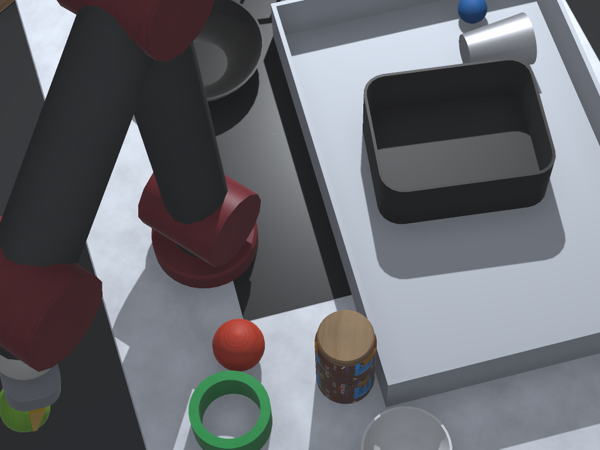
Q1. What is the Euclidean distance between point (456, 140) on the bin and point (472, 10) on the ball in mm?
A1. 206 mm

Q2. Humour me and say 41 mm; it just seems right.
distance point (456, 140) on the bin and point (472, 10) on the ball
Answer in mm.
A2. 206 mm

